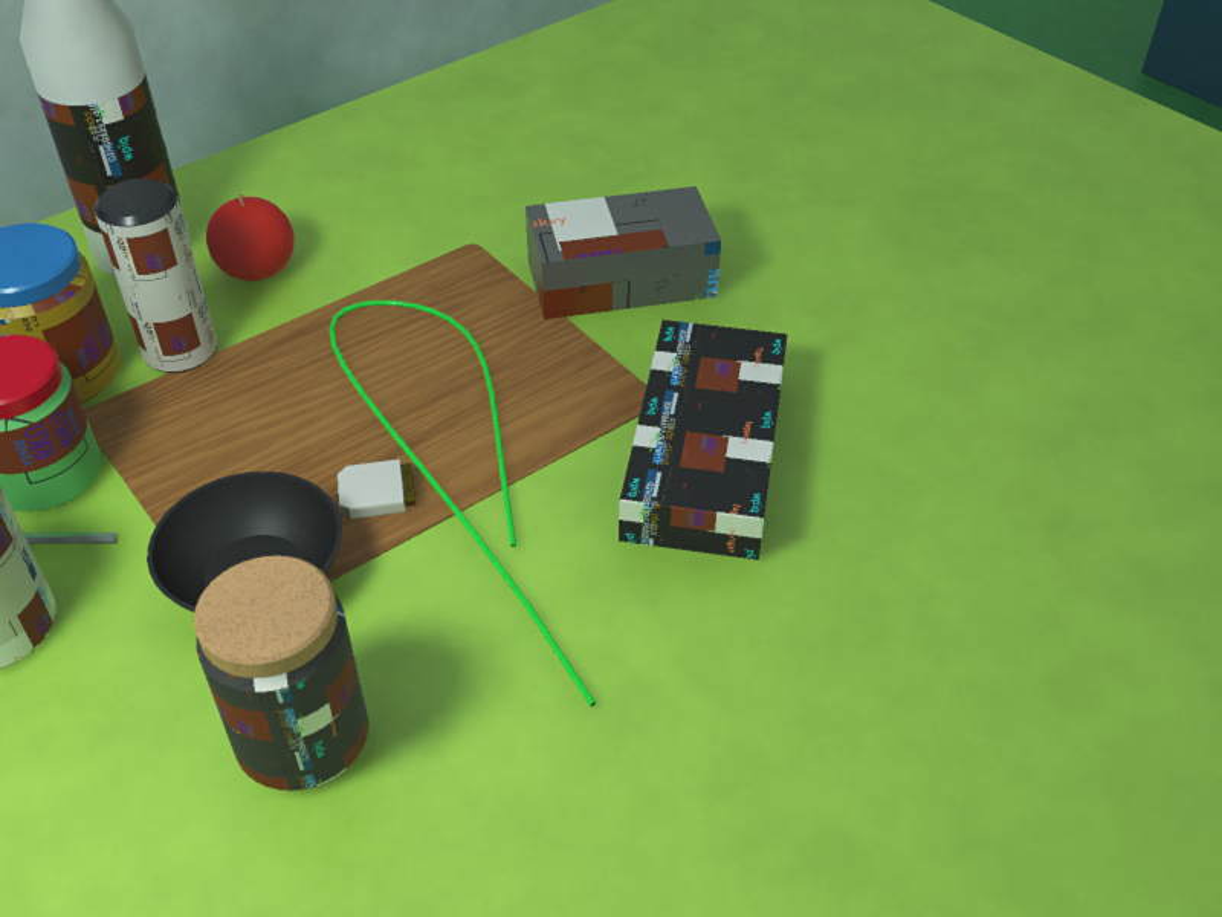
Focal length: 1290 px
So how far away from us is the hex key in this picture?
0.813 m.
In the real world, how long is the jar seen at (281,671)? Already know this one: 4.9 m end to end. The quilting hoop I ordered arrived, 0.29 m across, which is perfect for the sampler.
Roughly 0.128 m. The 4.9 m figure must have the wrong number or unit.
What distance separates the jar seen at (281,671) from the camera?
0.62 m.
